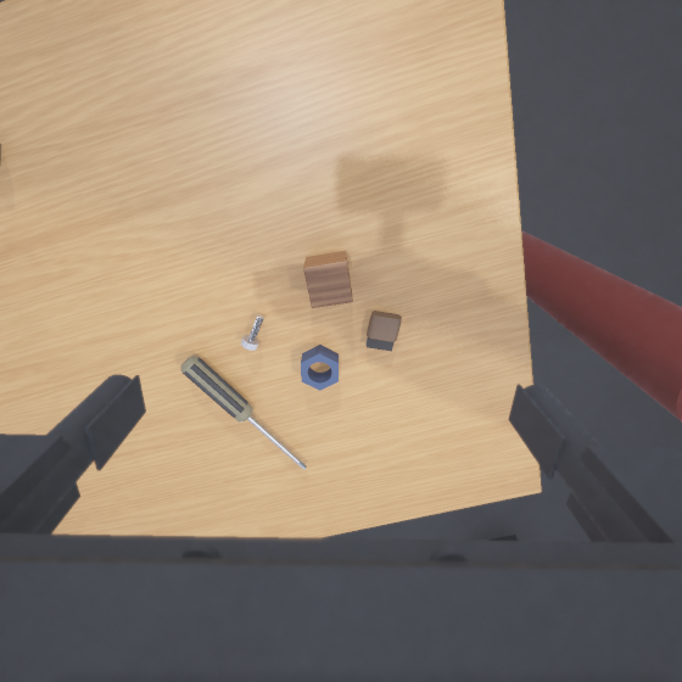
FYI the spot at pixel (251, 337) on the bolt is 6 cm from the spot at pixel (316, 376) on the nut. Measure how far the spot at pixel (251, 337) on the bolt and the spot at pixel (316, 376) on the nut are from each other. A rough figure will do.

6 cm.

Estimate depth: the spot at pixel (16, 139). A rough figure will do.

Approximately 24 cm.

